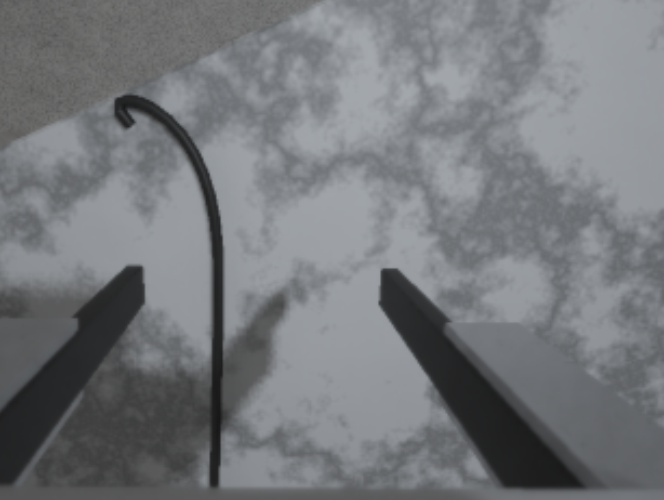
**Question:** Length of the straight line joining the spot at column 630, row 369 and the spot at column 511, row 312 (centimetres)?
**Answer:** 7.8 centimeters

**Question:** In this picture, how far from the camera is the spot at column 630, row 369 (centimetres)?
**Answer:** 29.5 centimeters

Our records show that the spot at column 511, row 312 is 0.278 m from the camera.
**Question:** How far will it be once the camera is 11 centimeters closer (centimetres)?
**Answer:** 16.8 centimeters

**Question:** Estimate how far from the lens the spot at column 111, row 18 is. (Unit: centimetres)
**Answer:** 87.1 centimeters

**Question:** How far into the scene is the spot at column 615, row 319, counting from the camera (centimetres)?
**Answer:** 28.6 centimeters

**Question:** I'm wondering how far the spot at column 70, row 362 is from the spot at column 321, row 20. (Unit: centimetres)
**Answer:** 19.5 centimeters

